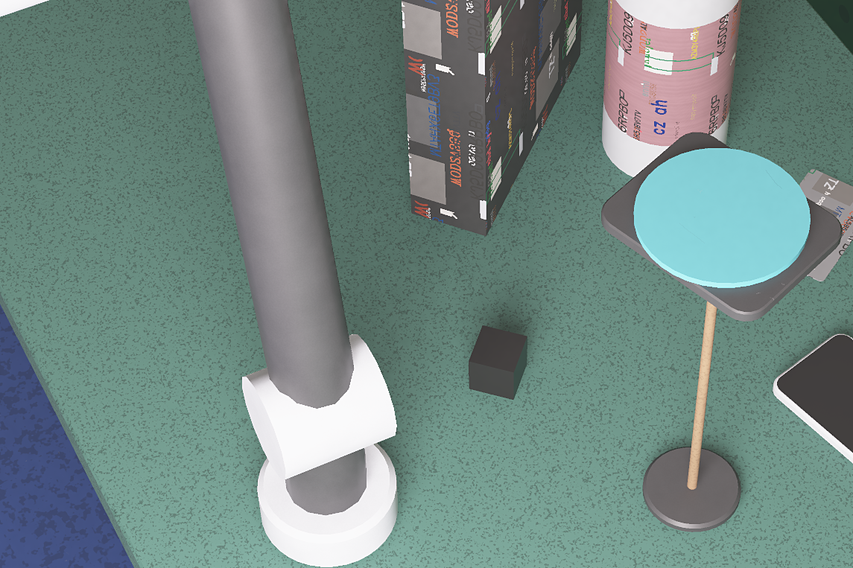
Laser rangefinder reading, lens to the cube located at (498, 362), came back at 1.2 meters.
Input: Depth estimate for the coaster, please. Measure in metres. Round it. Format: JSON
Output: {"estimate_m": 1}
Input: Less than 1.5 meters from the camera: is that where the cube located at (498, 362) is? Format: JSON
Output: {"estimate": true}
